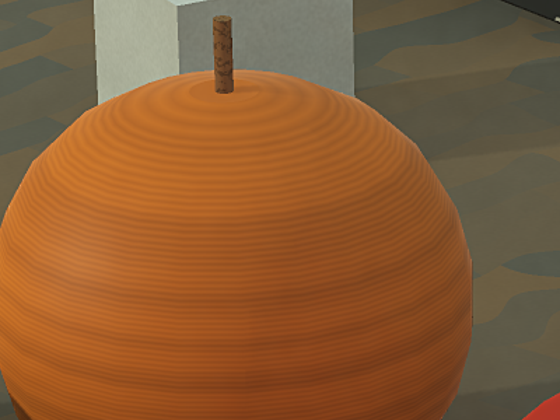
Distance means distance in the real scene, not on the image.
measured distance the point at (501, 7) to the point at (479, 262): 126 mm.
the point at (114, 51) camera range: 732 mm.
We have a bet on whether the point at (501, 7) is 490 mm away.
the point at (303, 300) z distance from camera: 561 mm.
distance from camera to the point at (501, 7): 802 mm.
